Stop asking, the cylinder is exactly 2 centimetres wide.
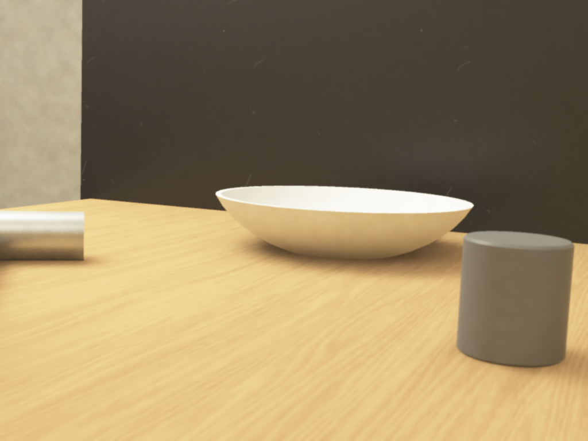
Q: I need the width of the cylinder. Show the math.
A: Actual span = 2.0 cm (from the question)
No estimate is needed, so the answer is 2.0 cm.
